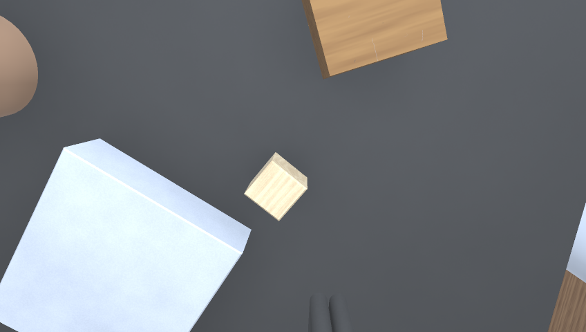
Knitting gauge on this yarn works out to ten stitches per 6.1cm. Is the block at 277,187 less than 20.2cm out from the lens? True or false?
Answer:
true
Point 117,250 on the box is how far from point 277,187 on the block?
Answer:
about 9.3cm
